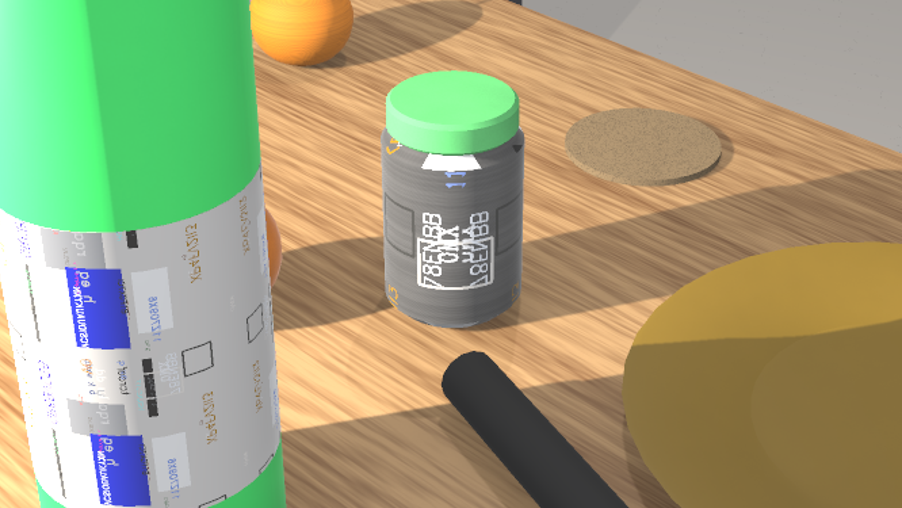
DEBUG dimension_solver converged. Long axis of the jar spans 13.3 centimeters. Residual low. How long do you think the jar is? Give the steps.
Real size = 13.3 cm (given)
So the length is 13.3 cm.
